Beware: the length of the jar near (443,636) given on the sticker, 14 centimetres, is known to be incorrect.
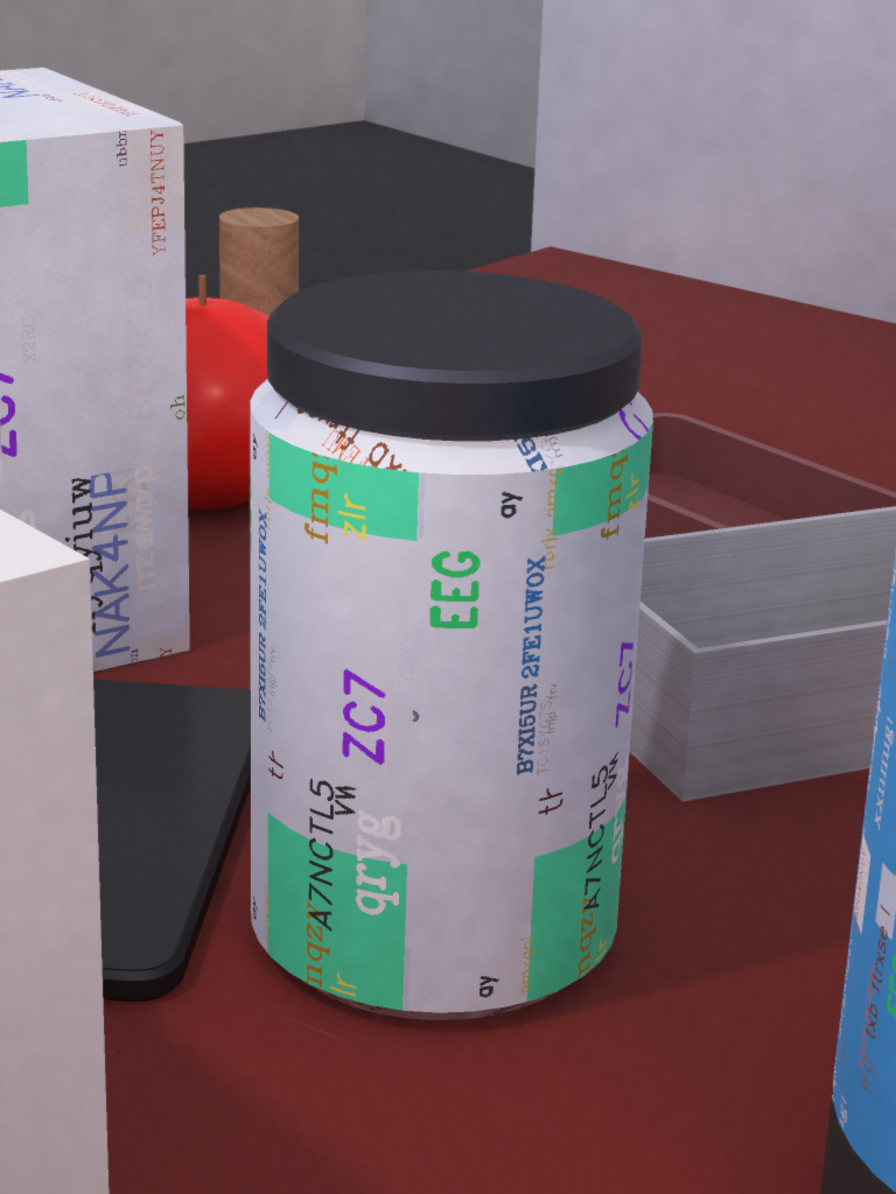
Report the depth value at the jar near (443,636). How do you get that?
True span ≈ 16.9 cm
Opposite edges: (452, 271), (452, 1019)
Span in the image = 1019 - 271 = 748 px
Focal length ≈ 2290 px
Depth = focal length * true span / span in the image = 2290 * 16.9 / 748 = 51.7 cm
